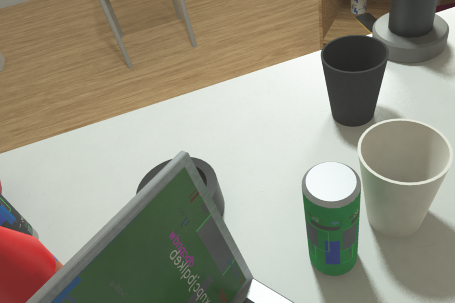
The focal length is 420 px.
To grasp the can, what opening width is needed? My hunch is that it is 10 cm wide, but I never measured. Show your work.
Distance ≈ 38.9 cm
Opposite edges: (305, 218), (359, 218)
Size in pixels = 359 − 305 = 54 px
Actual size = distance × size in pixels ÷ focal length = 38.9 × 54 ÷ 420 = 5.0 cm
